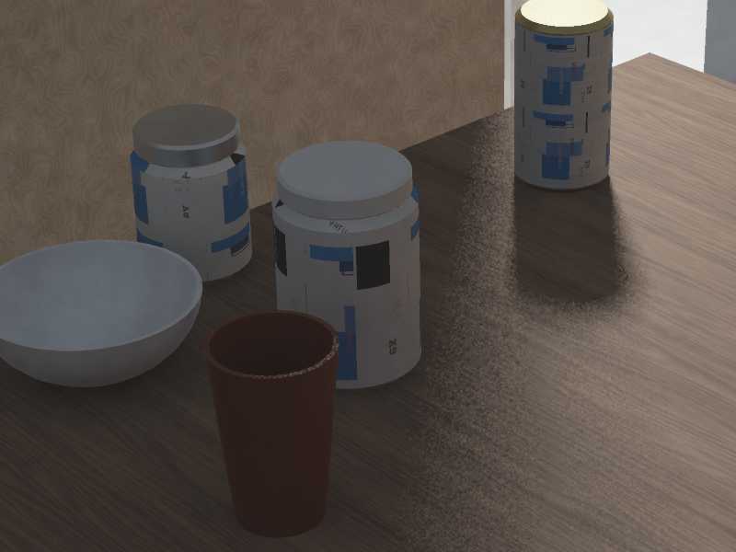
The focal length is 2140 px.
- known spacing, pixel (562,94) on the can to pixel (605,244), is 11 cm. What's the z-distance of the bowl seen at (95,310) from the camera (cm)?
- 135 centimeters
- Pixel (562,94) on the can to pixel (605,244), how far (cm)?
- 11 centimeters
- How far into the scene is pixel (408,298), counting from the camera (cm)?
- 125.8 centimeters
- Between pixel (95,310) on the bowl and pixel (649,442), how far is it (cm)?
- 36.6 centimeters
